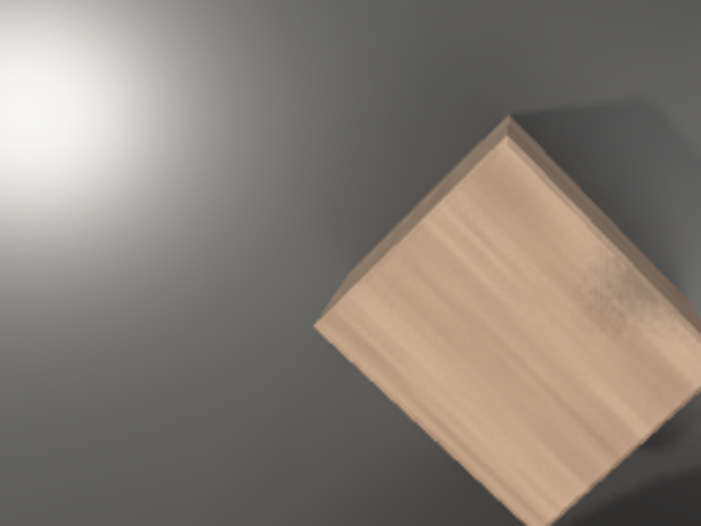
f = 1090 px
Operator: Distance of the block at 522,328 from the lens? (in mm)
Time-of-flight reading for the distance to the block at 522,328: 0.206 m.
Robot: 206
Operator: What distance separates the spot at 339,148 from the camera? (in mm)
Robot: 257
